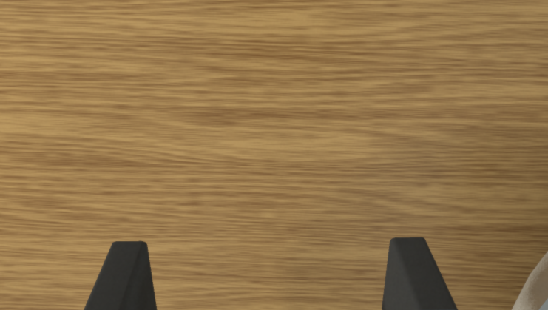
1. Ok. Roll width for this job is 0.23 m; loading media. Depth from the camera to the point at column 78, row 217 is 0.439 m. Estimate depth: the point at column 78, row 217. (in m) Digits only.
0.439
